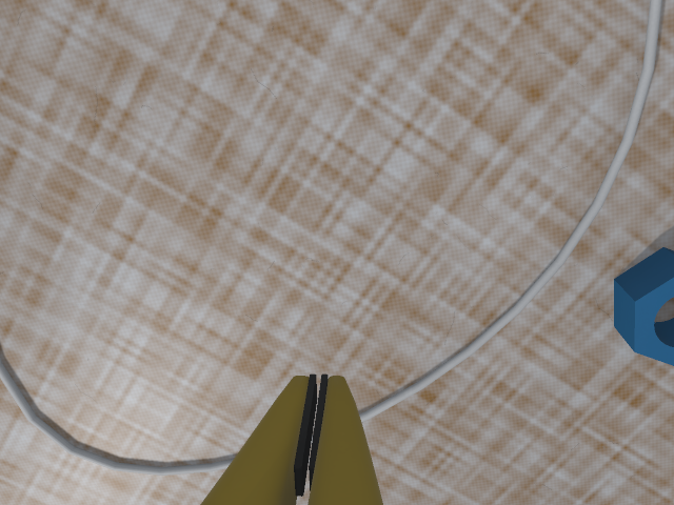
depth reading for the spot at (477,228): 22cm
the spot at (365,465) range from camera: 8cm
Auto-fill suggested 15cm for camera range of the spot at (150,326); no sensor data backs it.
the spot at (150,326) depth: 24cm
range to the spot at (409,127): 21cm
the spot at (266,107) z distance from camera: 21cm
